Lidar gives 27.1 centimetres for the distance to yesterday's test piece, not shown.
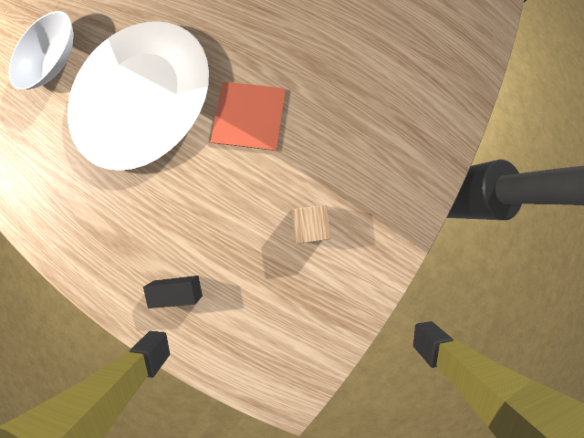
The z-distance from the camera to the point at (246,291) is 36.5 centimetres.
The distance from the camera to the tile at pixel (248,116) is 35.5 centimetres.
